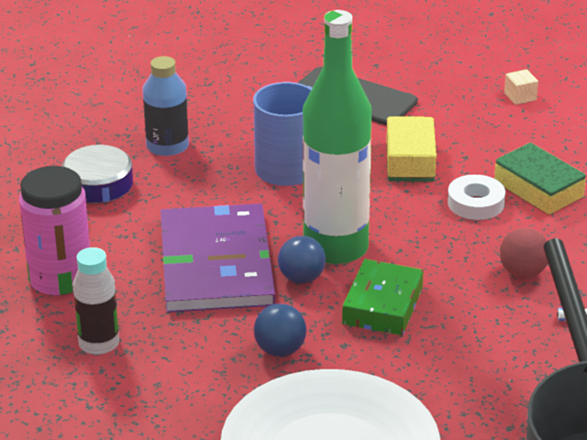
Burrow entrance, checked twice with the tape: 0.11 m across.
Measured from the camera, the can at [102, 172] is 2.1 m away.
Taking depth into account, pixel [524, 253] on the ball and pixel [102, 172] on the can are 0.5 m apart.
